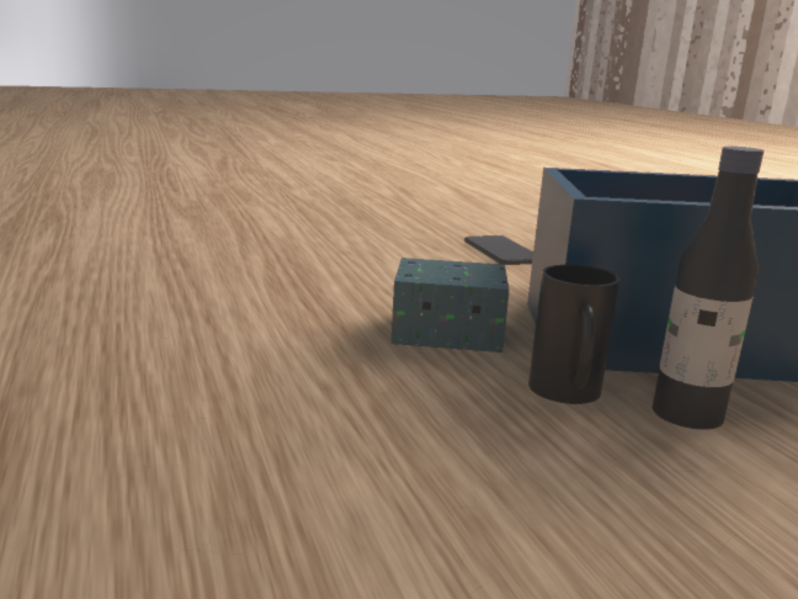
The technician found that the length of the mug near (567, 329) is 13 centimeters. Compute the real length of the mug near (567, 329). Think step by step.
Real span ≈ 13.0 cm (from the question)
Answer: 13.0 cm
